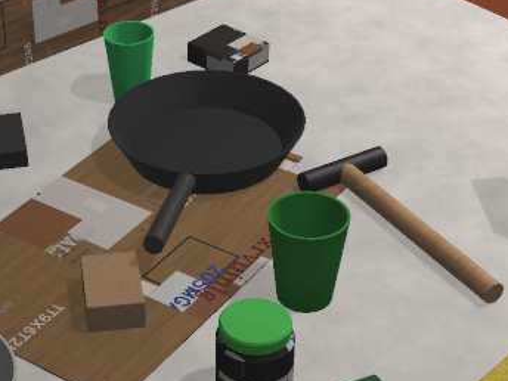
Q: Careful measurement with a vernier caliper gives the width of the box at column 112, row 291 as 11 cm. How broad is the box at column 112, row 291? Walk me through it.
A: Physical size ≈ 11.0 cm, as given
Answer: 11.0 cm
